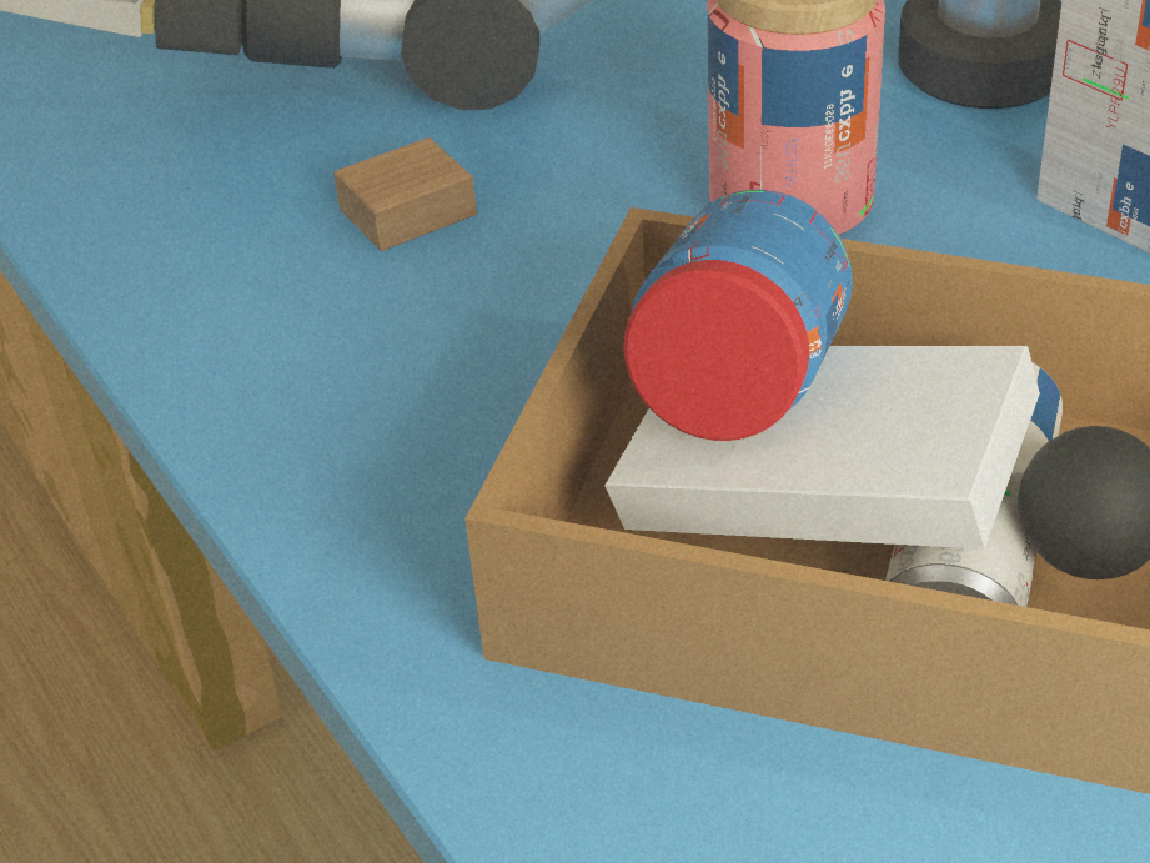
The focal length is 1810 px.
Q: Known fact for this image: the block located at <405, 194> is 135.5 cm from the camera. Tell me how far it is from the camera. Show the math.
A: Distance from the camera = 135.5 cm (given)
Answer: 135.5 cm
